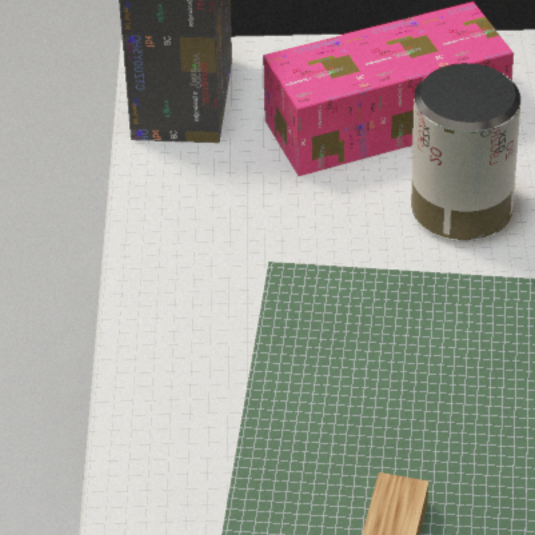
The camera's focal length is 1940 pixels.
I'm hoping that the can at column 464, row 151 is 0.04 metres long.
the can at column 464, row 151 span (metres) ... 0.13
